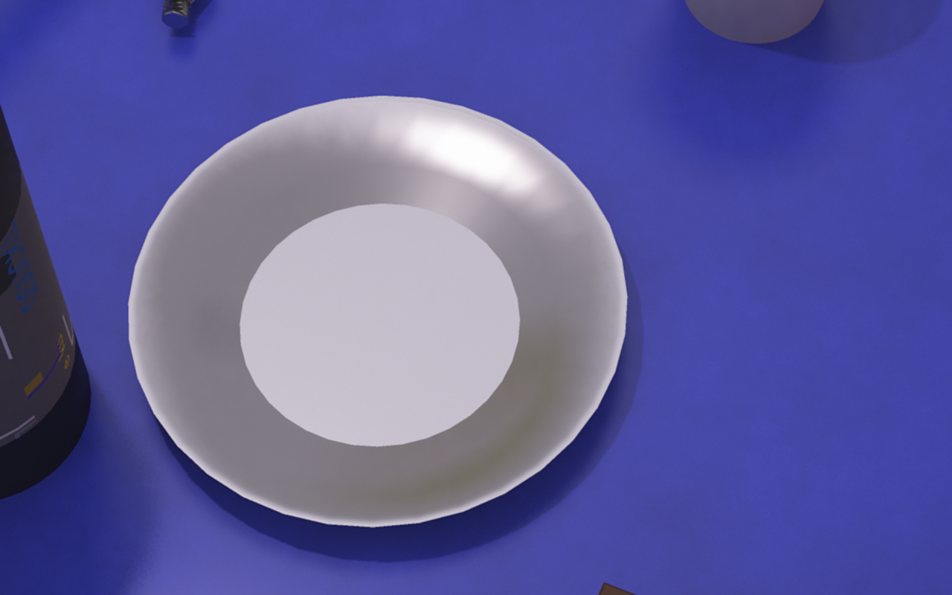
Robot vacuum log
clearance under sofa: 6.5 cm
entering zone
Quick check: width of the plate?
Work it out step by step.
Distance from the camera: about 96.1 cm
Opposite edges: (129, 333), (625, 288)
Apparent size = sqrt((625 - 129)^2 + (333 - 288)^2) = 498 px
Focal length: about 2410 px
Physical size = distance from the camera * apparent size / focal length = 96.1 * 498 / 2410 = 19.9 cm
